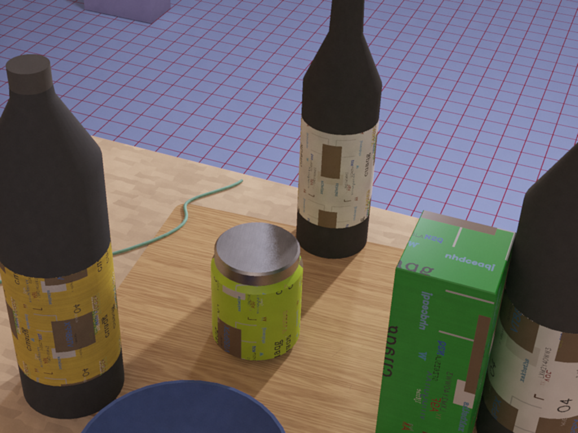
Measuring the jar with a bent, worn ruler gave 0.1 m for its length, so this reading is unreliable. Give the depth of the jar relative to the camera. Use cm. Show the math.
Physical size ≈ 12.4 cm
Endpoints: (256, 222), (256, 359)
Apparent size = 359 − 222 = 137 px
Focal length ≈ 960 px
Depth = focal length × physical size / apparent size = 960 × 12.4 / 137 = 86.9 cm
